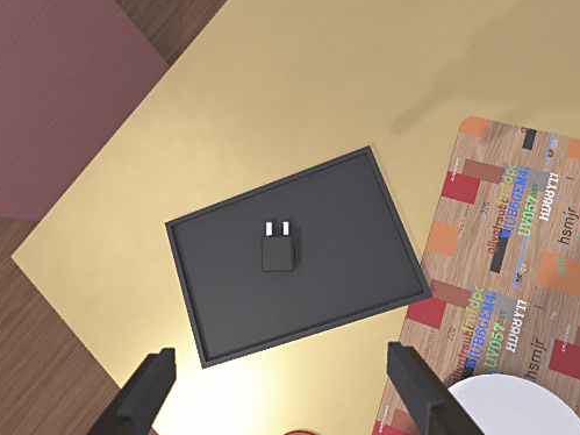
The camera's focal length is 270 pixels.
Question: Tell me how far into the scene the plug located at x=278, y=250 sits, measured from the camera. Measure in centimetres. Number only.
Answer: 33.3

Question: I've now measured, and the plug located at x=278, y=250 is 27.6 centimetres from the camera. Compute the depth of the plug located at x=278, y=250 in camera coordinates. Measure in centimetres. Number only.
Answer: 27.6

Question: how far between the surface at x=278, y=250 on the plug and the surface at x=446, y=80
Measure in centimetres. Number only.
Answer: 26.2

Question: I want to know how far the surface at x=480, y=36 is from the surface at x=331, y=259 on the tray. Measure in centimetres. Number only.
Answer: 29.6

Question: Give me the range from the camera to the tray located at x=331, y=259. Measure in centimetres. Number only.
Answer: 28.1

